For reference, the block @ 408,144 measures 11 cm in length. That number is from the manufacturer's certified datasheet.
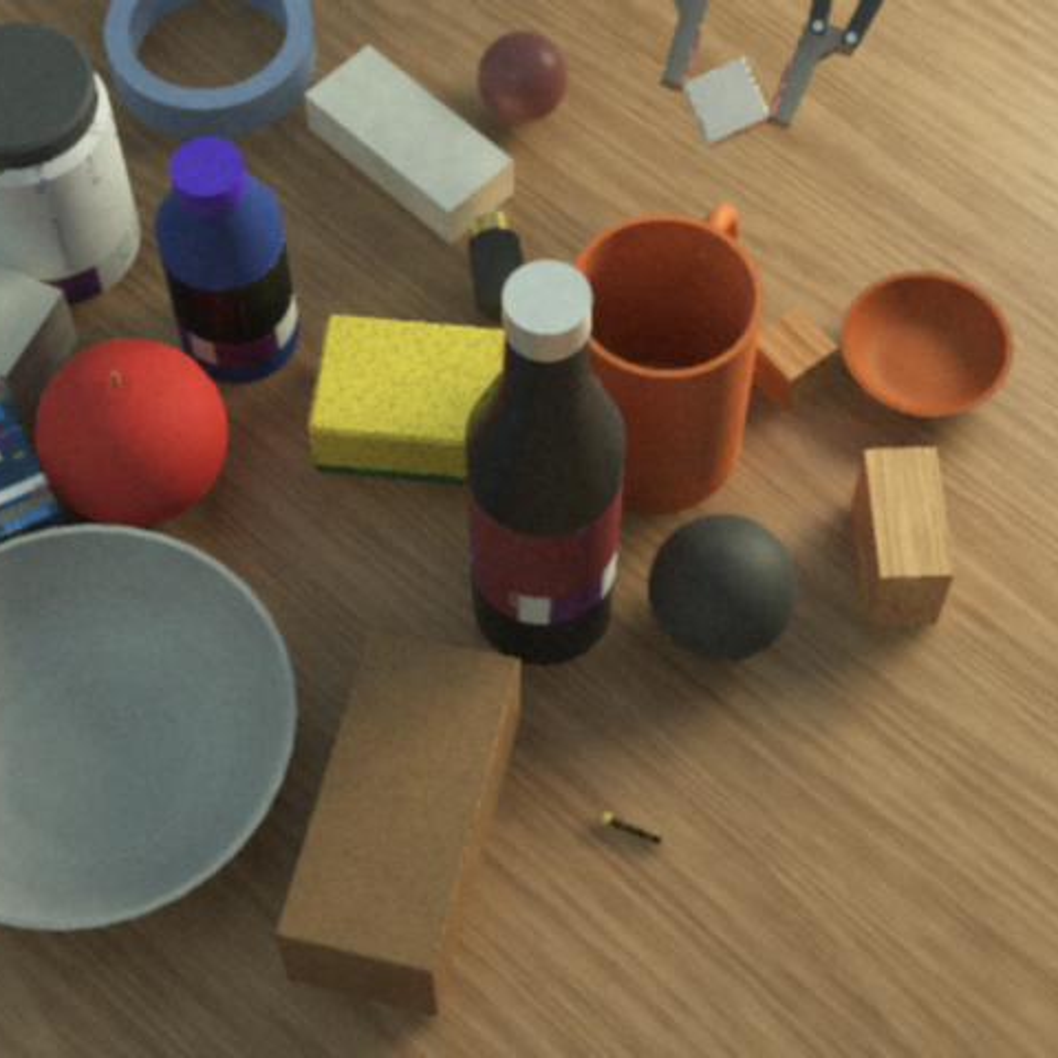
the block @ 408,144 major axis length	11 cm
